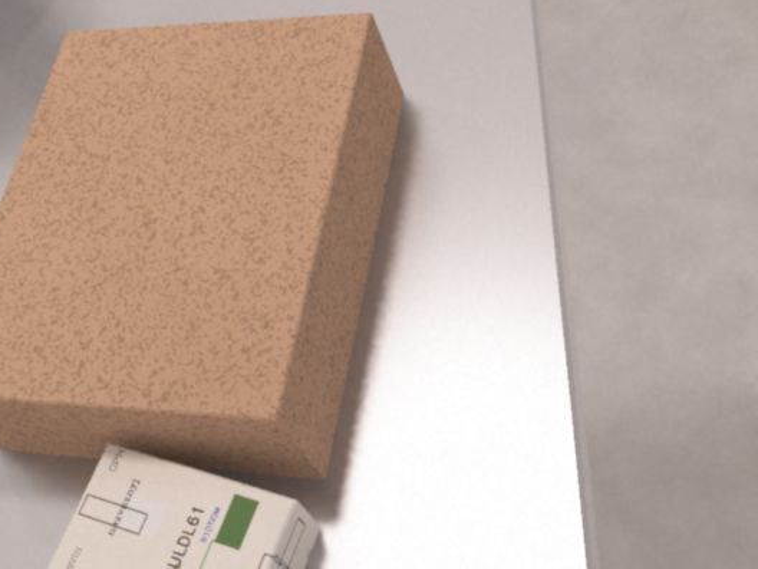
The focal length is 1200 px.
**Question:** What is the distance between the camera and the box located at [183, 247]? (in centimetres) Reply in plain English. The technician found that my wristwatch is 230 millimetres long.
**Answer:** Relative to the camera, the box located at [183, 247] sits at a depth of 42.8 cm.

